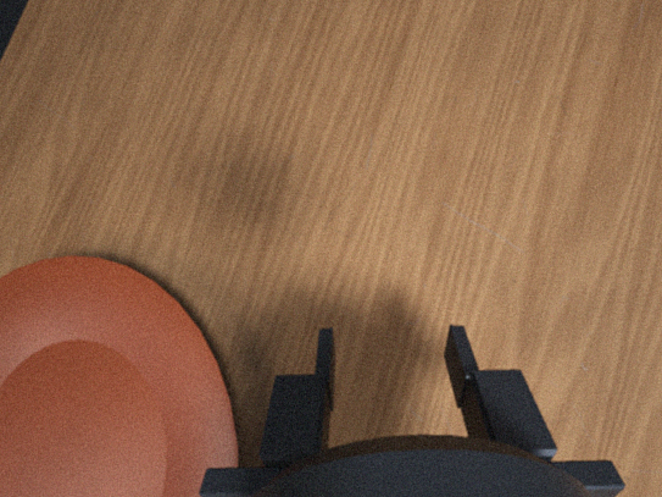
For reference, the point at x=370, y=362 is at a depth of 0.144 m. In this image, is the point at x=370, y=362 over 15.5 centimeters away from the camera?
No.
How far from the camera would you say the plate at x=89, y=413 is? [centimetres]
The depth is 17.2 centimeters.
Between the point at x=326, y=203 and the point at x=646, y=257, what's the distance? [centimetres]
I get 13.4 centimeters.
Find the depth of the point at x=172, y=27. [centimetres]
The depth is 20.8 centimeters.
